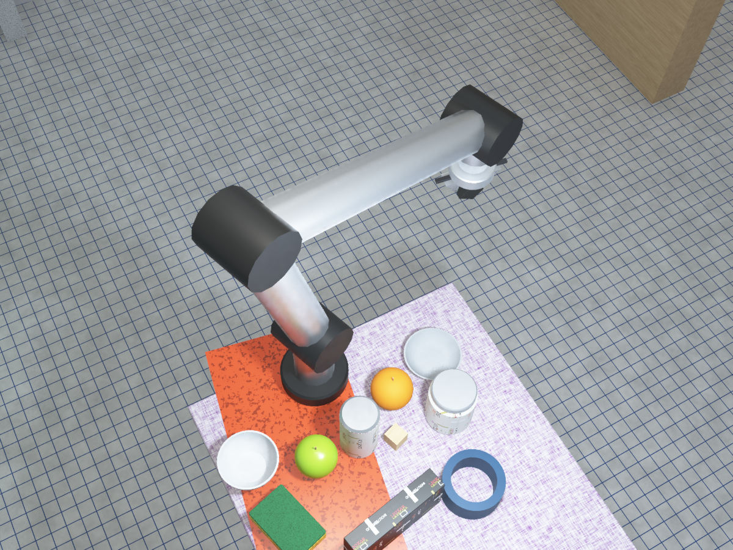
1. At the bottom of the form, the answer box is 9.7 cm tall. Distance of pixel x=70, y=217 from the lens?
280 cm.
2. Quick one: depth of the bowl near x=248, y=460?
151 cm.
